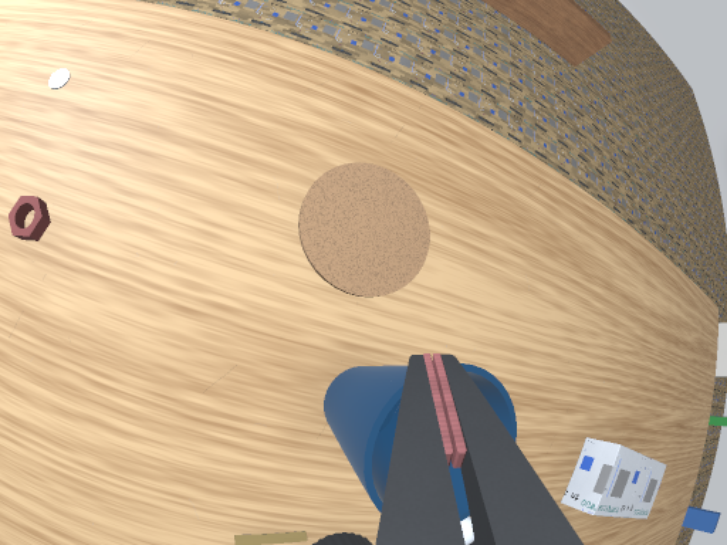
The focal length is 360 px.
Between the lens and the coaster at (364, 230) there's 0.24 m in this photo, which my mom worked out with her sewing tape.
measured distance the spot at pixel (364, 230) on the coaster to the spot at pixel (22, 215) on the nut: 0.236 m.
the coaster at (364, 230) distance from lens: 0.24 m.
